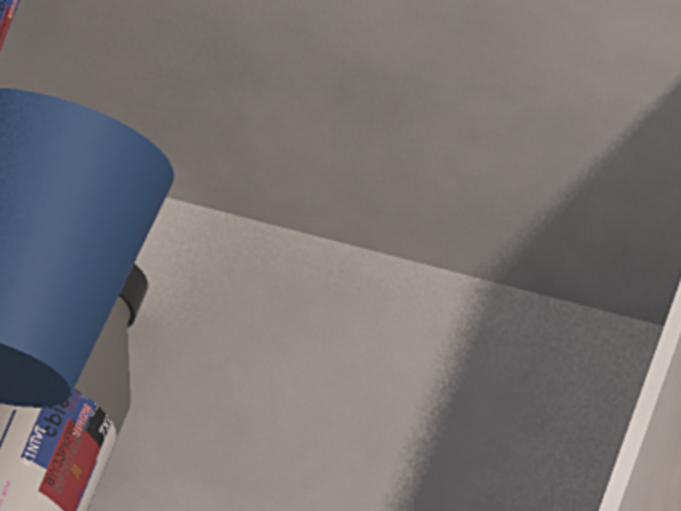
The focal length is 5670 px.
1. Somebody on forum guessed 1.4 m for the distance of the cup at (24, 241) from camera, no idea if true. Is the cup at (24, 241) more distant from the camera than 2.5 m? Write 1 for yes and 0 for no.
0
